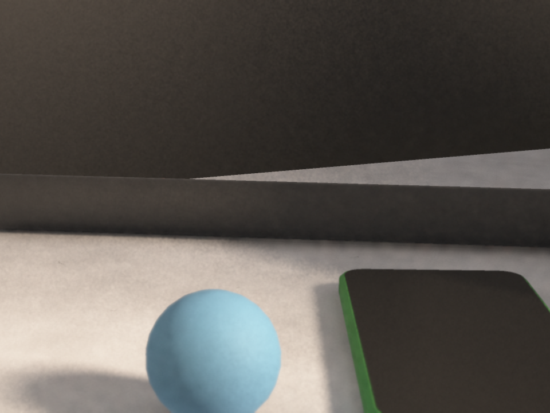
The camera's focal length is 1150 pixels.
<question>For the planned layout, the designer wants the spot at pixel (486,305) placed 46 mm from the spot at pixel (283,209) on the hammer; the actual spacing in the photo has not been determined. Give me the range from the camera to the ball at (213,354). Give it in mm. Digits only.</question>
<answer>291</answer>
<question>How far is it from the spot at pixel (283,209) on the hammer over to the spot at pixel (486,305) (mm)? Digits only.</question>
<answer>126</answer>
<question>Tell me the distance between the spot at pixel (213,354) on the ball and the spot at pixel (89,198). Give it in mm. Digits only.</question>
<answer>221</answer>
